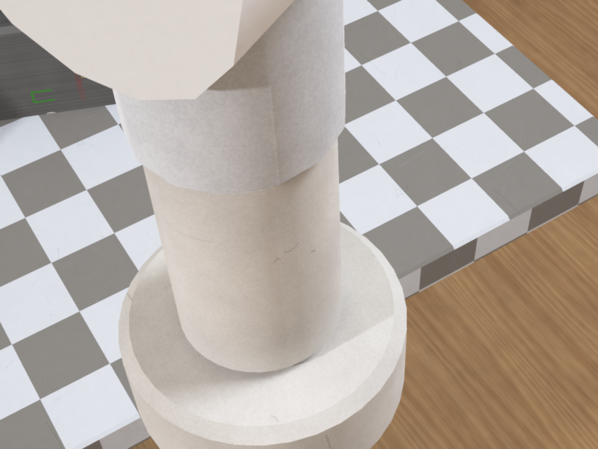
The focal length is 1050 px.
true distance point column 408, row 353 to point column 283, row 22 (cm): 150
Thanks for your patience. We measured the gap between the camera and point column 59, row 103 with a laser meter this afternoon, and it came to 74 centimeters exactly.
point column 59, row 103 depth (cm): 74
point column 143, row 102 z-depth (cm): 22
